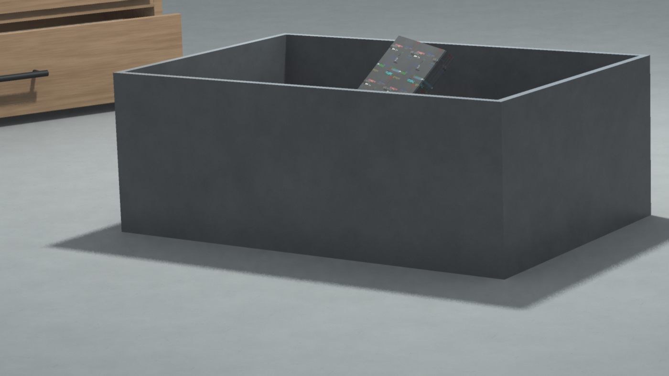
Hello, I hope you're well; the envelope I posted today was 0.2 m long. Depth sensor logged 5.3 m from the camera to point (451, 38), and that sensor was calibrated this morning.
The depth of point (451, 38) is 5.3 m.
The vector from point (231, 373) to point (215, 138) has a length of 0.7 m.
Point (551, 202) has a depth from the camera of 3.1 m.
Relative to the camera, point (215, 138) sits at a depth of 3.3 m.
